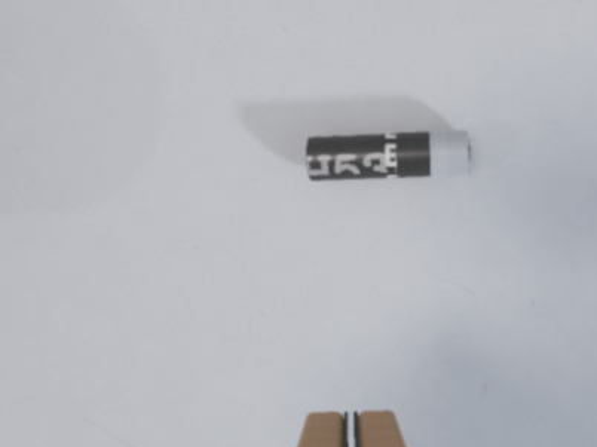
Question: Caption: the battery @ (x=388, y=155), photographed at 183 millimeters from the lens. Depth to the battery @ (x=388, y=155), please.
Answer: Based on your figure, 183 millimeters.

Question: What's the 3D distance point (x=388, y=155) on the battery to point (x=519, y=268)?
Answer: I get 55 millimeters.

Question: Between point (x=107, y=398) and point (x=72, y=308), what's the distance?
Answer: 34 millimeters

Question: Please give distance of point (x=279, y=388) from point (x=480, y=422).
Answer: It comes to 67 millimeters.

